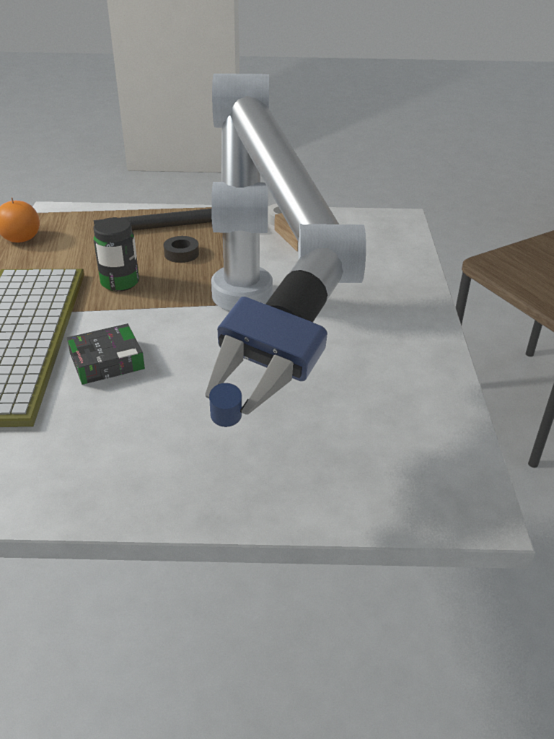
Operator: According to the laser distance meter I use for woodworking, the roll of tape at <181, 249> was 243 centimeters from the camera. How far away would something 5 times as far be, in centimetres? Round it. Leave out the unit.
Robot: 1215
